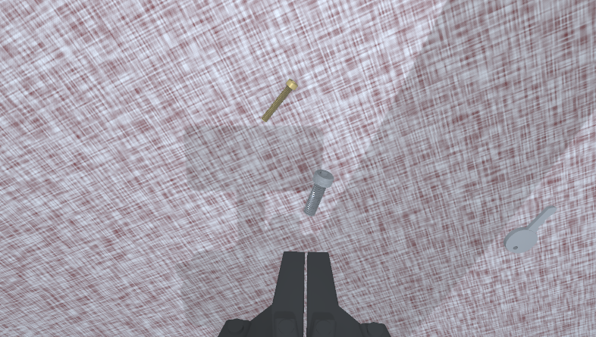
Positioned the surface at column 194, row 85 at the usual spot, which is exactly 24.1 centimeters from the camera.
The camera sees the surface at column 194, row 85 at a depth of 24.1 centimeters.
